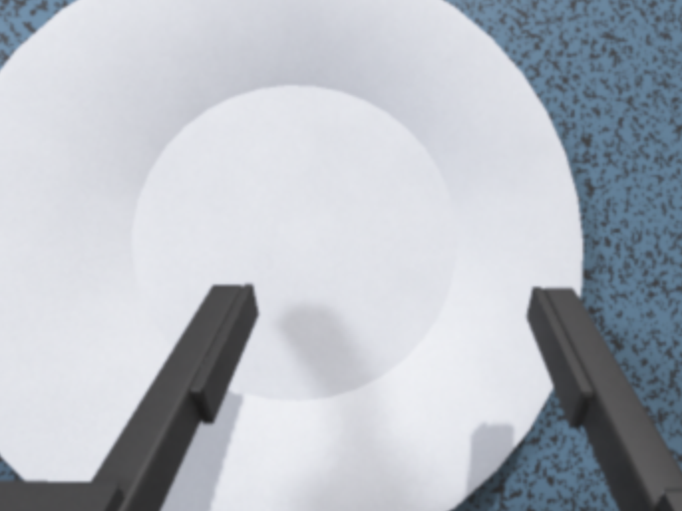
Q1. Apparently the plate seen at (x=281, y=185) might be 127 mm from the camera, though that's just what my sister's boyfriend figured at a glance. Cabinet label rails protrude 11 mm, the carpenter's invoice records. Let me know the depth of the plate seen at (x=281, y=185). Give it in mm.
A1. 120 mm

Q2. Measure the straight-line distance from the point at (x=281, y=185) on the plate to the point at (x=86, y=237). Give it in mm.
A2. 49 mm

